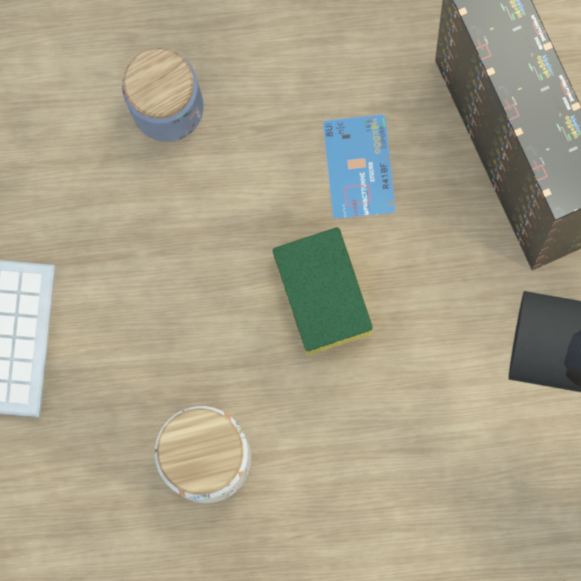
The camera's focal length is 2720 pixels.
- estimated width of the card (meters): 0.05
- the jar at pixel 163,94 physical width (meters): 0.06
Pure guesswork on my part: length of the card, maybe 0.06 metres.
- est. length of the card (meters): 0.09
